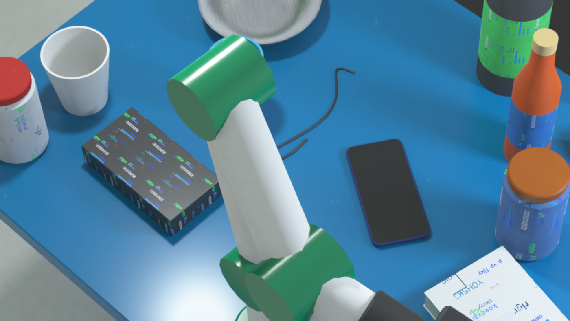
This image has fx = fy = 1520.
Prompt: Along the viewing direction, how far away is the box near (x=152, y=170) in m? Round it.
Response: 2 m.

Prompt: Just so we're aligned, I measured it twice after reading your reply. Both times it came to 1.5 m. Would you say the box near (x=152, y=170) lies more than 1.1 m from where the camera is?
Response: Yes.

